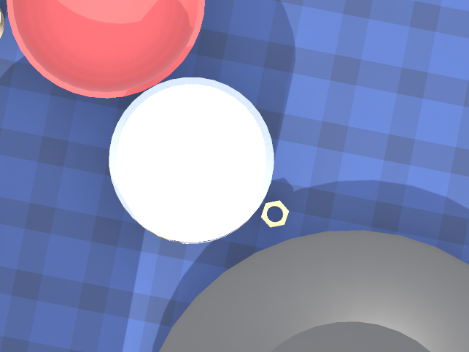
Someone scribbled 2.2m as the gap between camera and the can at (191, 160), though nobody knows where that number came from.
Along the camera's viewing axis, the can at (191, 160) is 1.3m out.
